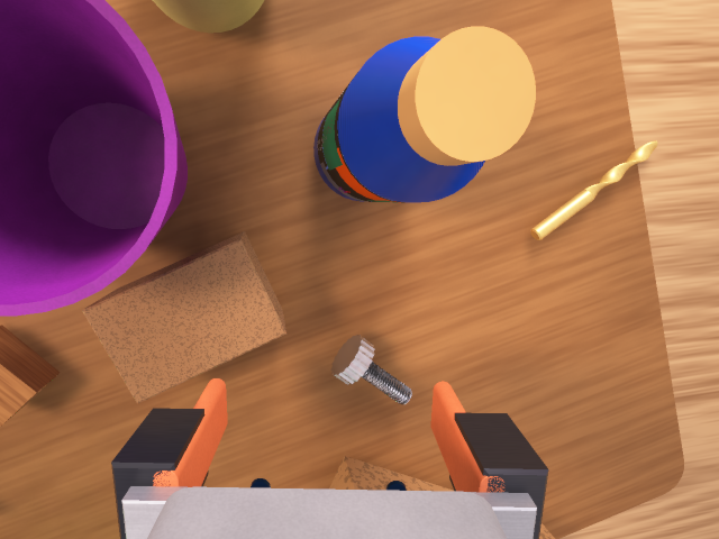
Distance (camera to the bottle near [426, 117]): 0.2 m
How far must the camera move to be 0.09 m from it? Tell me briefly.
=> Going by the figure you gave, it's 0.11 m.
